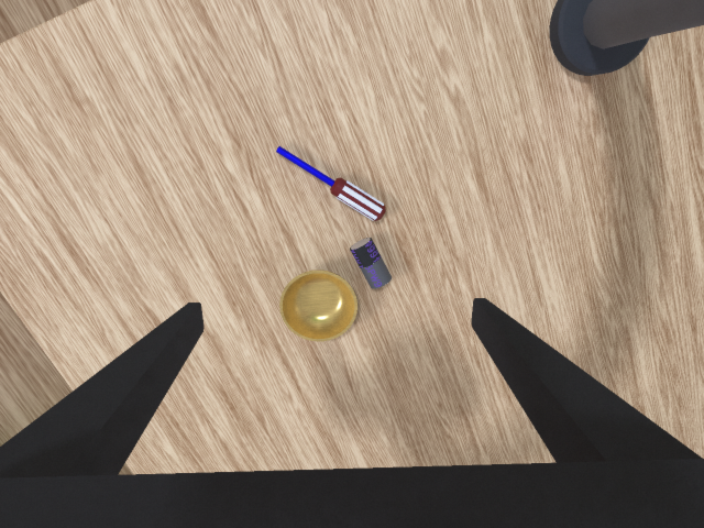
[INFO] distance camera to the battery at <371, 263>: 44.7 centimeters
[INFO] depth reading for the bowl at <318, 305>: 48.4 centimeters
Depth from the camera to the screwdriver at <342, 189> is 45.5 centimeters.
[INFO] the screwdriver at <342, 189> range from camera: 45.5 centimeters
